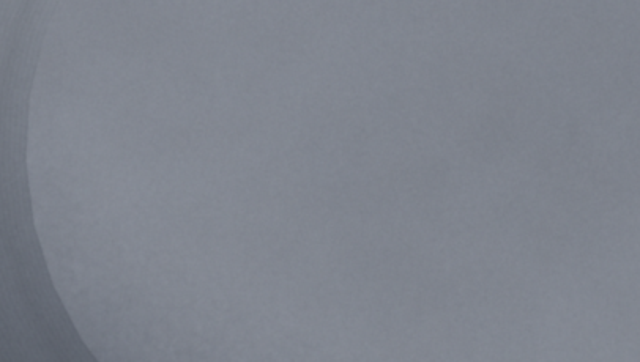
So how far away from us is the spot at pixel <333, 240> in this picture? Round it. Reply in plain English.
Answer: 28 cm from the camera.
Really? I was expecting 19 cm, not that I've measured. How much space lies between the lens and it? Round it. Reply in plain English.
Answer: 28 cm from the camera.
